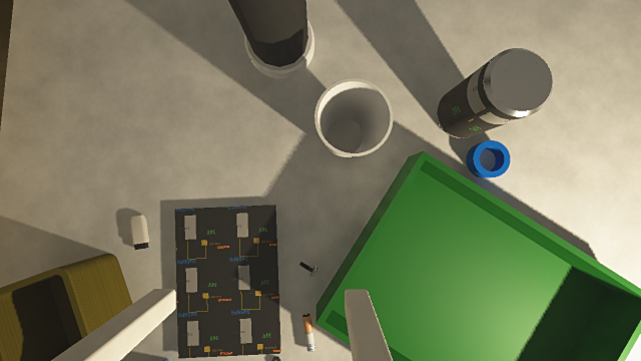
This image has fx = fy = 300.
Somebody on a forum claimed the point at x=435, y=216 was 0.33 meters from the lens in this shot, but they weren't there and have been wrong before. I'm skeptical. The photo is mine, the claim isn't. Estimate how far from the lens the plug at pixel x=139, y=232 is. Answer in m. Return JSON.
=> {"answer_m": 0.38}
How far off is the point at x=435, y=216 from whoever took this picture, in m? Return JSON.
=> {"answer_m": 0.391}
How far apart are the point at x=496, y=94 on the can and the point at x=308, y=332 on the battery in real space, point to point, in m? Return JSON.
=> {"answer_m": 0.34}
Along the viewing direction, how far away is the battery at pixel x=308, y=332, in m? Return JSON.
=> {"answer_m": 0.376}
